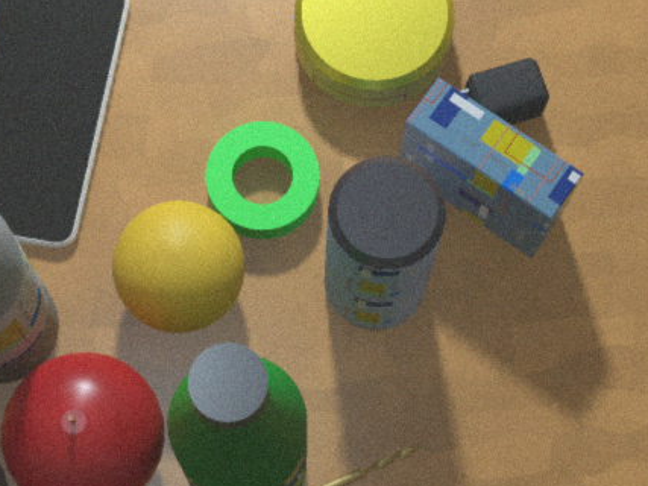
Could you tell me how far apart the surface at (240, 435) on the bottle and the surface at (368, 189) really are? 5.7 in
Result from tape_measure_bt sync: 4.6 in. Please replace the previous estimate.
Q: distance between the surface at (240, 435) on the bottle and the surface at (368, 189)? 4.6 in
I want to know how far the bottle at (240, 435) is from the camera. 20.7 in
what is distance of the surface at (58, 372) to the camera 25.1 in
